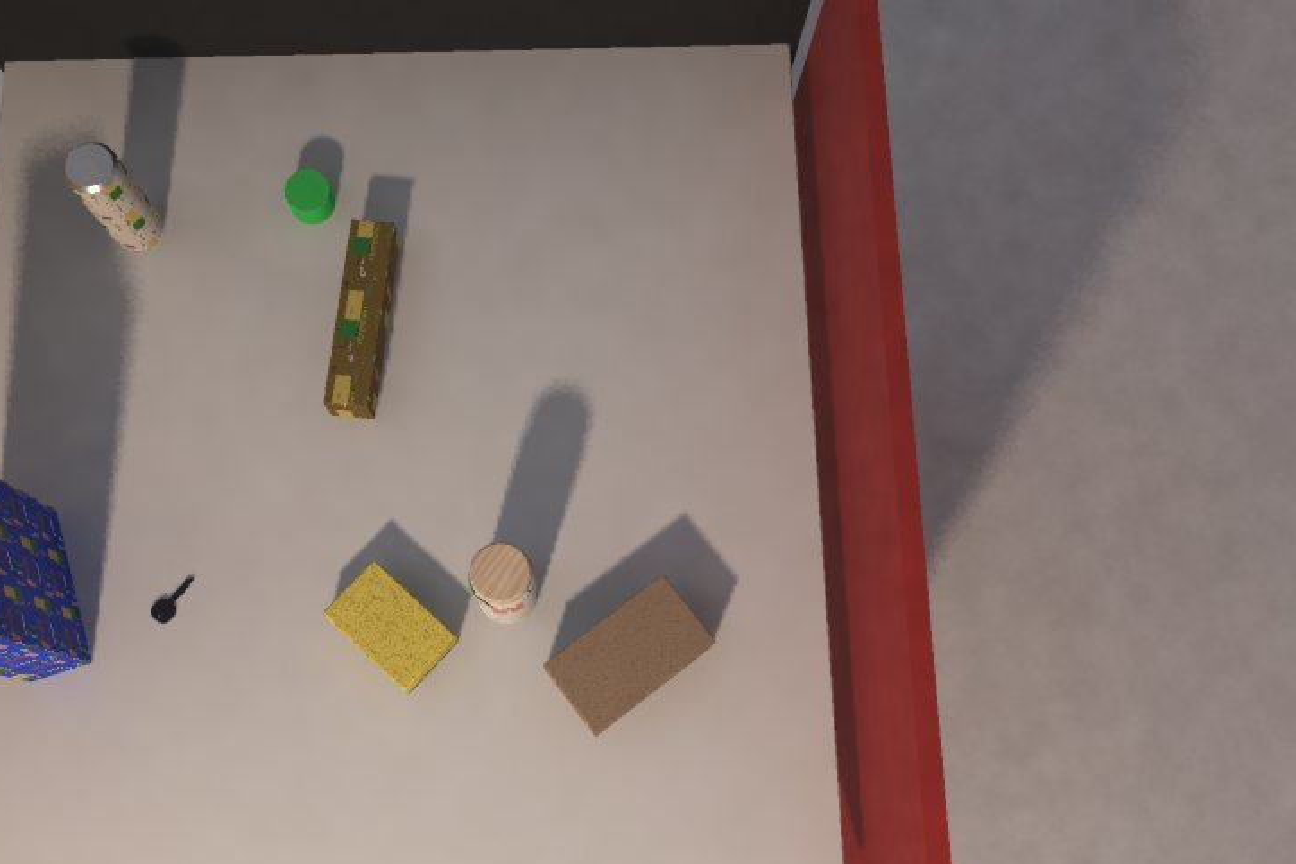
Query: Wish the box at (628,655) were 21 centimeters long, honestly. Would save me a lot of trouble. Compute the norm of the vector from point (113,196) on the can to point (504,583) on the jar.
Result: Straight line: 53.9 centimeters.
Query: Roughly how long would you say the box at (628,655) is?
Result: Approximately 14.3 centimeters.
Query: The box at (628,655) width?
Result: Just about 8.2 centimeters.
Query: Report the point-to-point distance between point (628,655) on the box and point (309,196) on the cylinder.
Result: 57.9 centimeters
